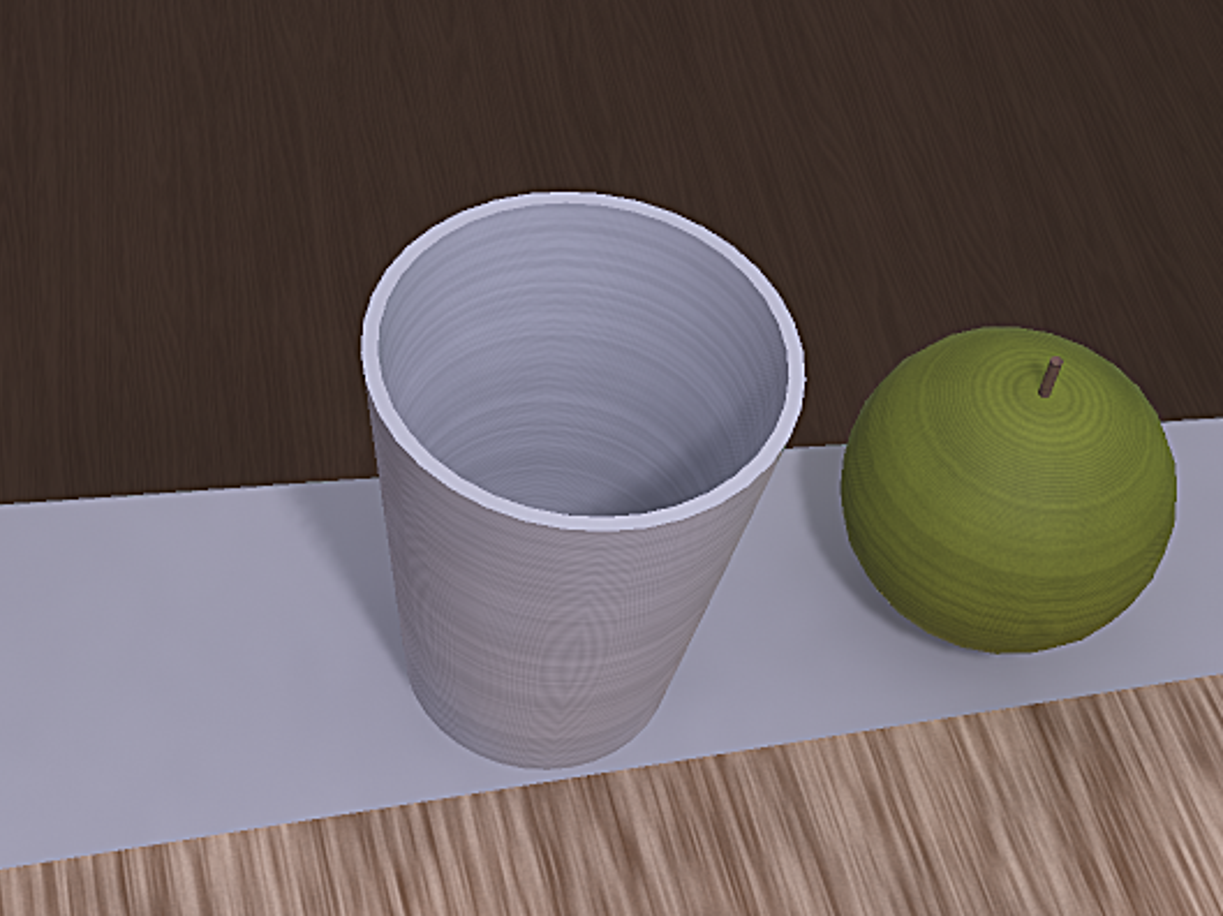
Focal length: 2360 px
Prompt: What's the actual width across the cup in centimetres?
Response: 7.5 cm.

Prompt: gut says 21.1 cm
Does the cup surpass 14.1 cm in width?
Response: Nope.

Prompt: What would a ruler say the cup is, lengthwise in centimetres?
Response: 11.5 cm.

